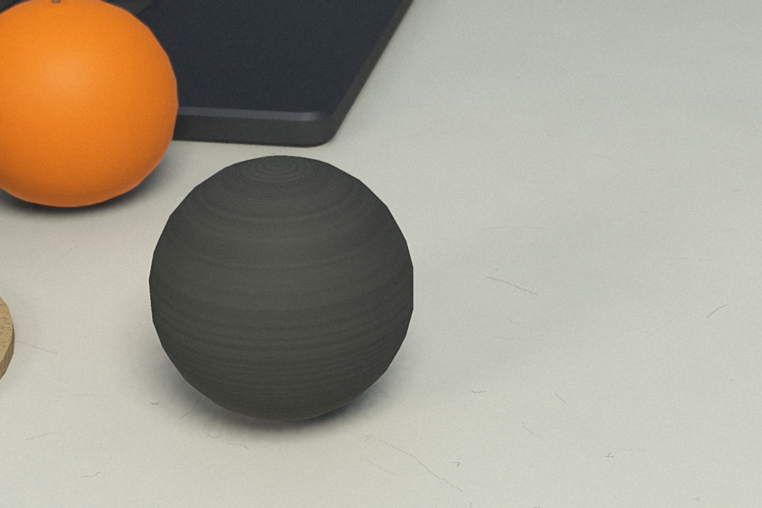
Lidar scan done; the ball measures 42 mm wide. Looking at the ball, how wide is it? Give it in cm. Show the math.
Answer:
Physical span ~ 4.2 cm (given)
No estimate is needed, so the answer is 4.2 cm.
